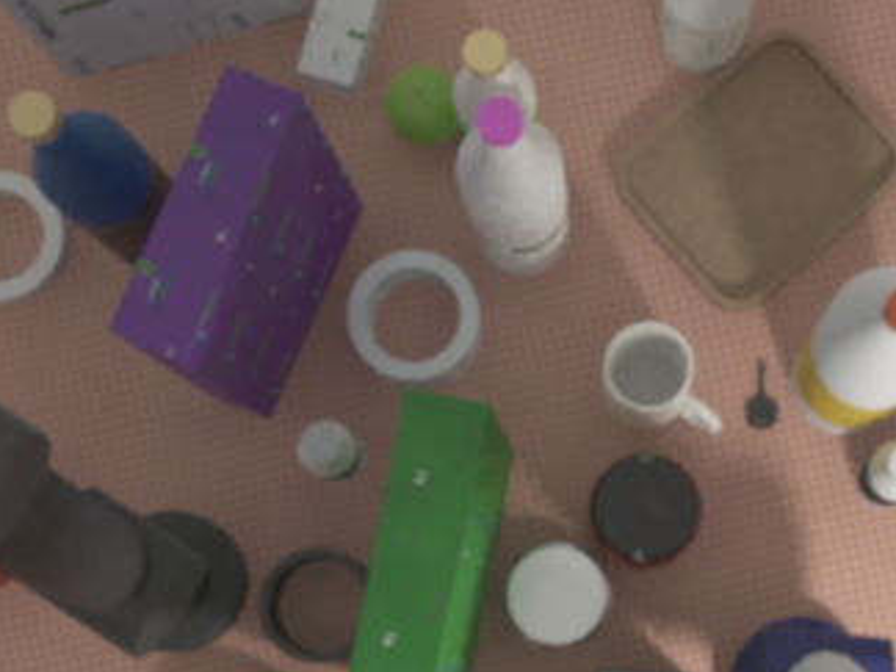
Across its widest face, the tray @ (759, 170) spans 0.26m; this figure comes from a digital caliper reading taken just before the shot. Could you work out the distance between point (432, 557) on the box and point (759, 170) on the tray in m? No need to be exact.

0.65m

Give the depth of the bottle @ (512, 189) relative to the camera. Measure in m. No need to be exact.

1.56m

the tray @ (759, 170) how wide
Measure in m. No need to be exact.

0.26m

